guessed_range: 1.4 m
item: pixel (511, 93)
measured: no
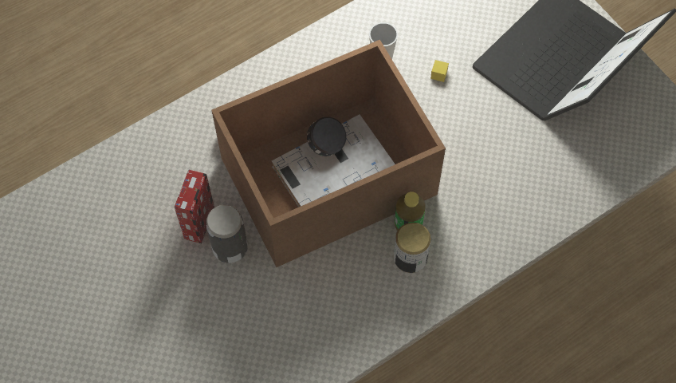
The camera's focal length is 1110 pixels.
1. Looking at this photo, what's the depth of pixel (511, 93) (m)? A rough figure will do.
2.6
